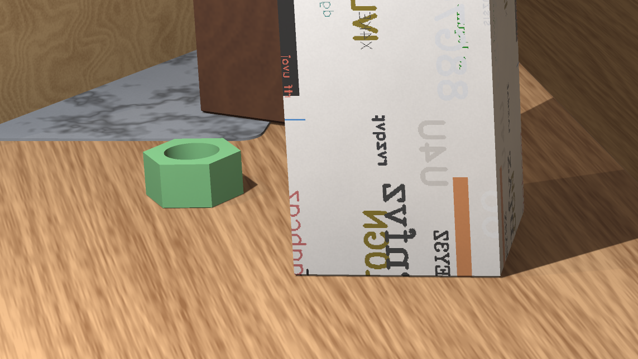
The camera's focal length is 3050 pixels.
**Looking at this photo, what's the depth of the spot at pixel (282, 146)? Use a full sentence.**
The spot at pixel (282, 146) sits 119 cm from the camera.

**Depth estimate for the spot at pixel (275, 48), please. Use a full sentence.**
The camera sees the spot at pixel (275, 48) at a depth of 120.5 cm.

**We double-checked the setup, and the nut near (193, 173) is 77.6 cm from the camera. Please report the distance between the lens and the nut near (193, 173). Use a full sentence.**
The nut near (193, 173) sits 77.6 cm from the camera.

